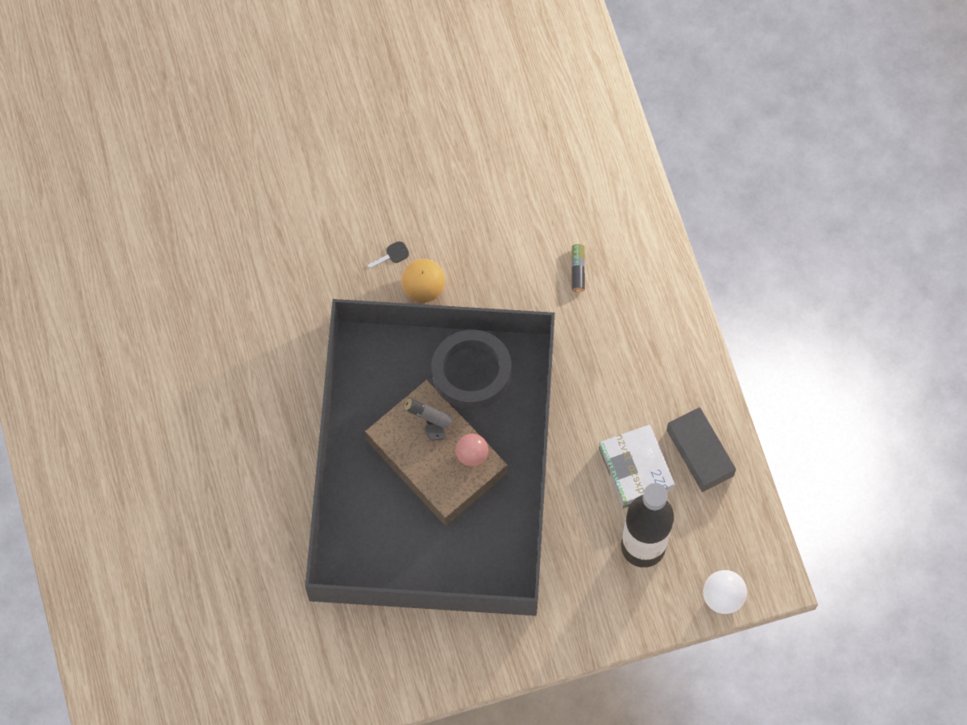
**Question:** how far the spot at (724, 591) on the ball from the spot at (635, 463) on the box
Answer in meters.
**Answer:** about 0.21 meters

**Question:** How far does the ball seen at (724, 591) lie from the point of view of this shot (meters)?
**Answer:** about 2.98 meters

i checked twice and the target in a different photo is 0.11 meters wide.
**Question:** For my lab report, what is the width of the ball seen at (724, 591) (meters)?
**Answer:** about 0.06 meters

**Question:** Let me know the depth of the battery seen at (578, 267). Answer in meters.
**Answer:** about 3.18 meters

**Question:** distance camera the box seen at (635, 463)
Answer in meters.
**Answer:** about 3.07 meters

